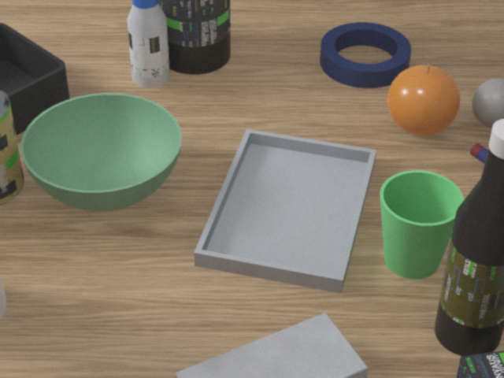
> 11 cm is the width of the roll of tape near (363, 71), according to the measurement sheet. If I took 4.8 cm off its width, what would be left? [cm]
6.2
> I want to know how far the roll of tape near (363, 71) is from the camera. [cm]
119
